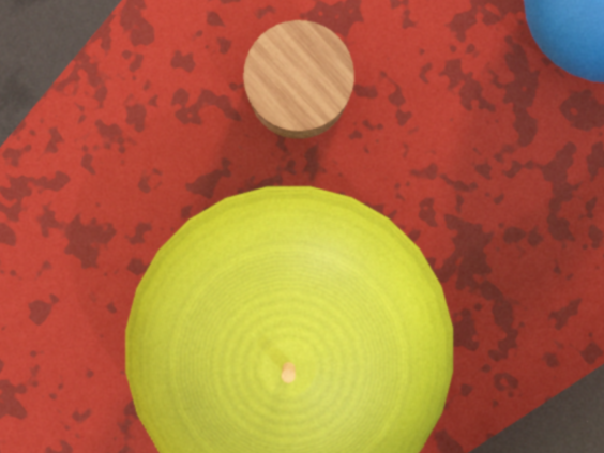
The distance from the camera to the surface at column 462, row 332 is 11 in.
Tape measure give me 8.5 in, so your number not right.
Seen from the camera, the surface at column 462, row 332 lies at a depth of 8.5 in.
